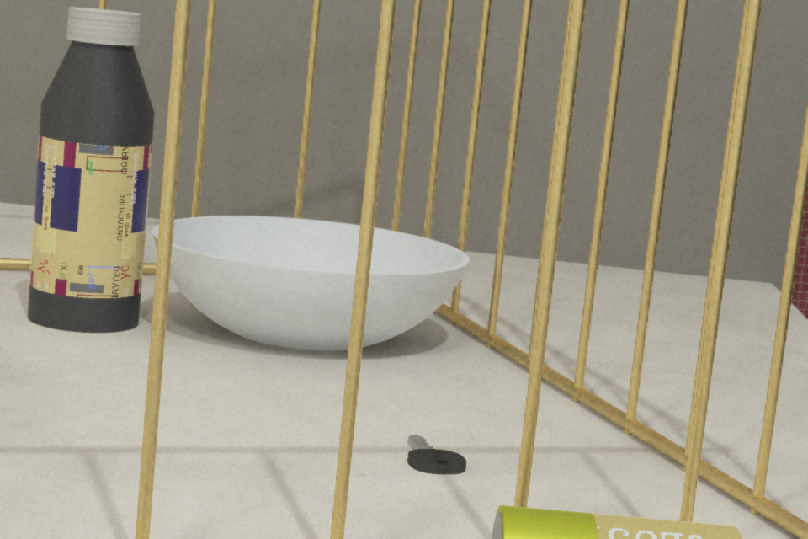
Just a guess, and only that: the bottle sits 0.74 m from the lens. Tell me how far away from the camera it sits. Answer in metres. Depth: 0.721 meters.
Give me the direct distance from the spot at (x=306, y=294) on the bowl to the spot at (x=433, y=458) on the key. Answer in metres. Somewhere around 0.137 meters.
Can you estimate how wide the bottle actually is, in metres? Approximately 0.046 meters.
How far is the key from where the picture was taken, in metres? 0.586 meters or so.
